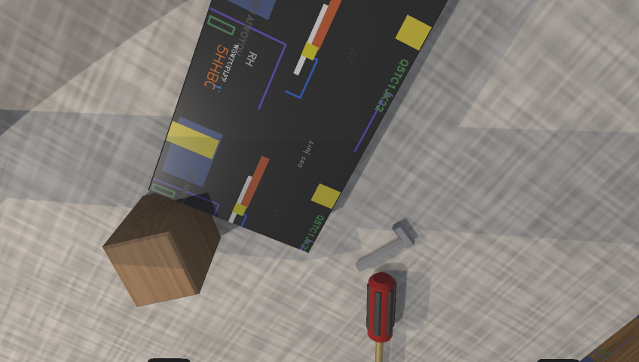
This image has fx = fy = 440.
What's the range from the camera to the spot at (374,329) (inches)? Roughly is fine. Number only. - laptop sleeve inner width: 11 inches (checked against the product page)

13

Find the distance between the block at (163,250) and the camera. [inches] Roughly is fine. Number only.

9

